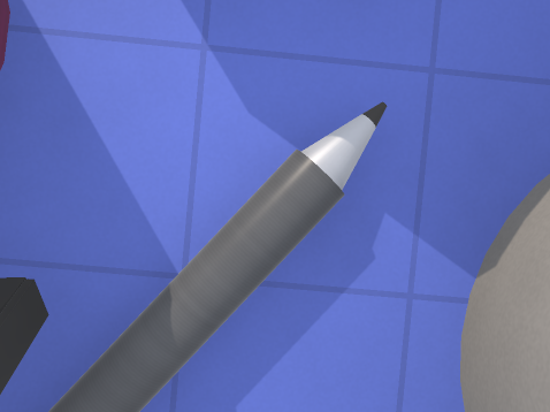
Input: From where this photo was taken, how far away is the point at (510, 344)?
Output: Roughly 71 millimeters.
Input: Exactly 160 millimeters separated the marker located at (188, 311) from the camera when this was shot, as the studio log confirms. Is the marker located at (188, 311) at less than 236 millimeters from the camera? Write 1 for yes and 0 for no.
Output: 1
